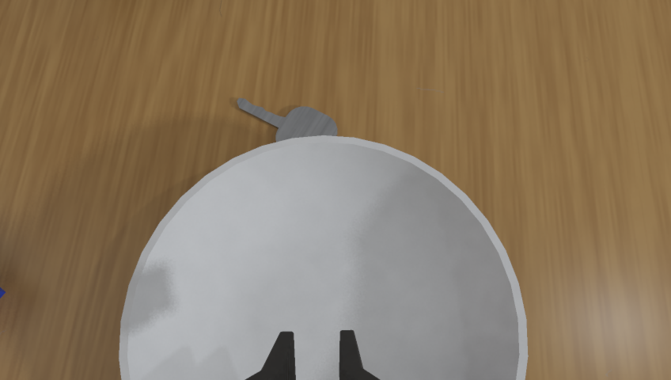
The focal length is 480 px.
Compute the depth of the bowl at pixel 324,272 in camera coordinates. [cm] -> 20.9 cm.
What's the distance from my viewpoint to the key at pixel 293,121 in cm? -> 23.4 cm.
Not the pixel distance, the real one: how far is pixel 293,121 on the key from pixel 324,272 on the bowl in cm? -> 7.6 cm.
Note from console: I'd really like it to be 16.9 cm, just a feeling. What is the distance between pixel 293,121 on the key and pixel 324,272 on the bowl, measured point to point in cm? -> 7.6 cm.
